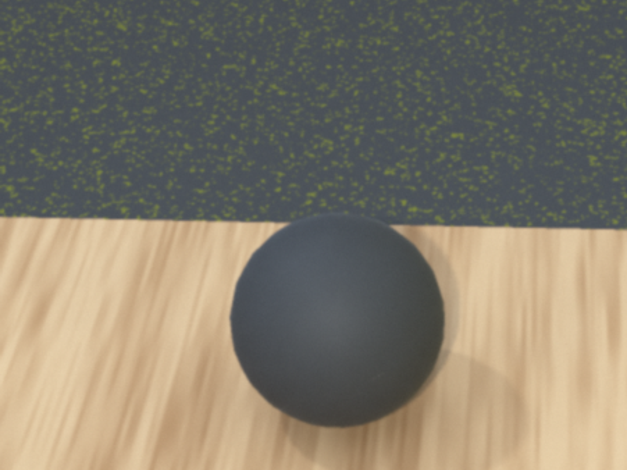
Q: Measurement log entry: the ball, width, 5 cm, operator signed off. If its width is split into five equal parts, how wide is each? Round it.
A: 1 cm
